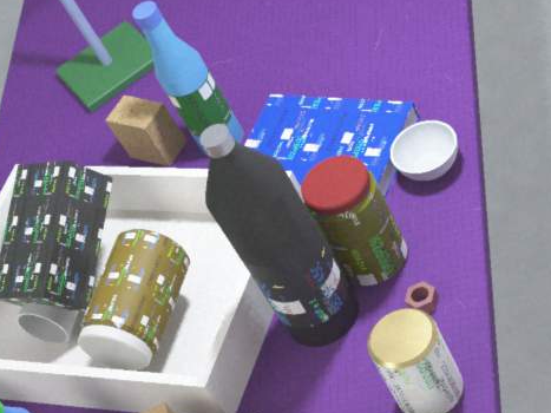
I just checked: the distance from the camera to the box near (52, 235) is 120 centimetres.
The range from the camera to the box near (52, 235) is 120 centimetres.
